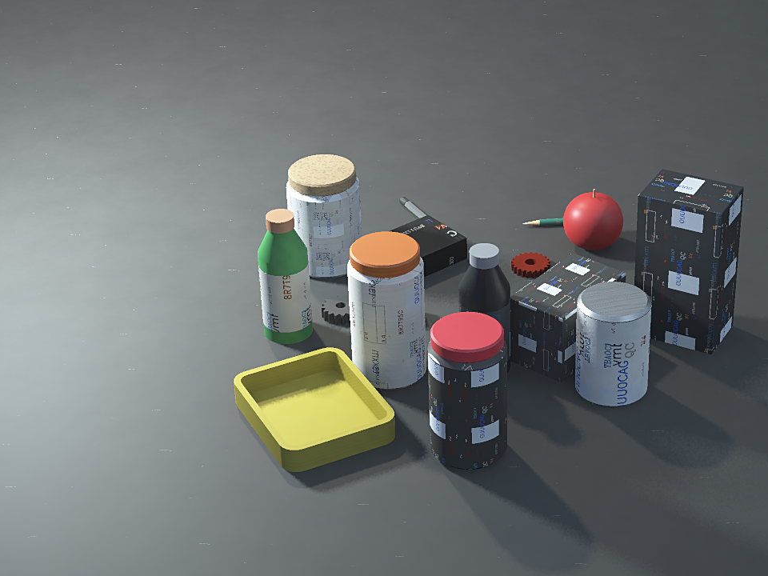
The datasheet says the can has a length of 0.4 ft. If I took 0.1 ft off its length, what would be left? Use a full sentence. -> That comes to 0.3 ft.
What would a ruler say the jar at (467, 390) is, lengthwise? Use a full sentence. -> The true length of the jar at (467, 390), not its pixel size, is 0.5 ft.
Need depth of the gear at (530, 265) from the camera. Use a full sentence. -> The camera is separated from the gear at (530, 265) by 6.5 ft.
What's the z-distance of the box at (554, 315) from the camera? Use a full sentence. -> The distance between the lens and the box at (554, 315) is 5.8 ft.
